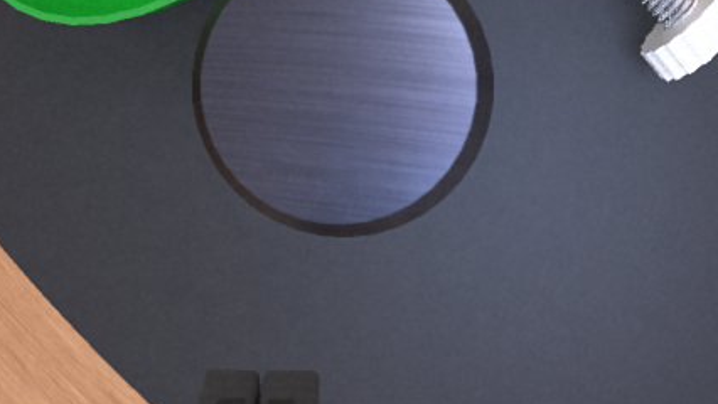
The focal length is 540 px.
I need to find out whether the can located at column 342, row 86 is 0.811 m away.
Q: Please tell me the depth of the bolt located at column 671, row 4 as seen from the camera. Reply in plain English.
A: The bolt located at column 671, row 4 sits 0.173 m from the camera.
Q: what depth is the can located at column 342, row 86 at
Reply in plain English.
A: The can located at column 342, row 86 is at a depth of 0.107 m.
